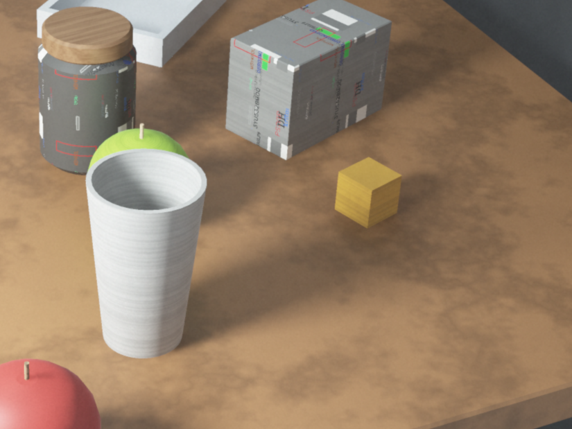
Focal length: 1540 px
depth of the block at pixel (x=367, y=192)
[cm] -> 103.1 centimetres
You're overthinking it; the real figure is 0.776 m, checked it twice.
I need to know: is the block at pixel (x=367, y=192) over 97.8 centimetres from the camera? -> No
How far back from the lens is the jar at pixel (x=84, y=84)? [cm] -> 77.4 centimetres
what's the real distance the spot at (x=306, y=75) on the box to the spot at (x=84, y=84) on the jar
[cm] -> 12 centimetres
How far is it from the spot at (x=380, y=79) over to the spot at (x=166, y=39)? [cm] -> 13.2 centimetres
